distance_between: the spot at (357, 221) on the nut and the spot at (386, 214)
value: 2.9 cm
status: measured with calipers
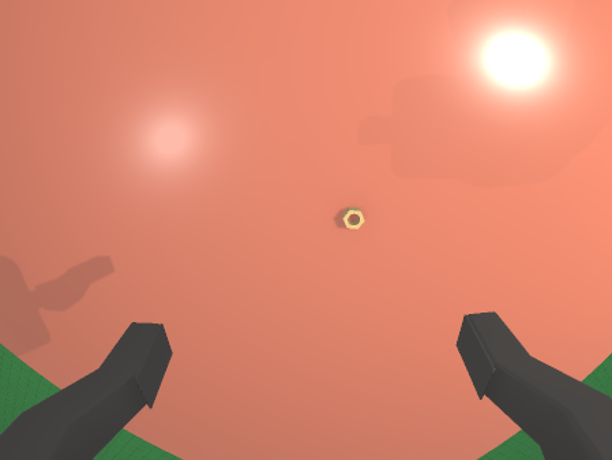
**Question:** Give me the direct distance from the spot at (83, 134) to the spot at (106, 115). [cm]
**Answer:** ~3.4 centimetres

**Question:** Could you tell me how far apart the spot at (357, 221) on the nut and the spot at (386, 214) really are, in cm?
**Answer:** 2.9 centimetres

